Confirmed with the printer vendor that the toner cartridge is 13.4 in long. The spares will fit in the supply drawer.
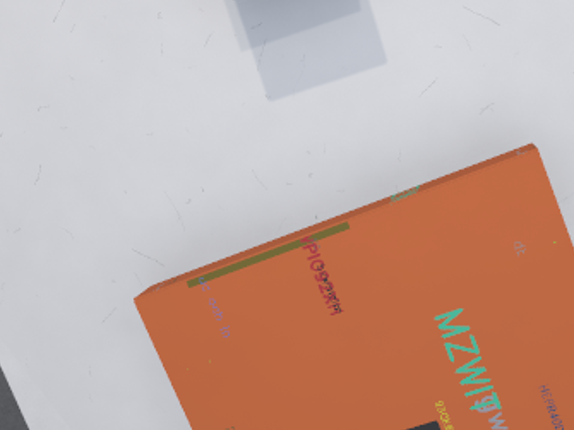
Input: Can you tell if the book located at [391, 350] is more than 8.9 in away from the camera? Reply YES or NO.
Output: YES
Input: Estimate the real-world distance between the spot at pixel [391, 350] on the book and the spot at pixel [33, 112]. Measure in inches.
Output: 8.7 in
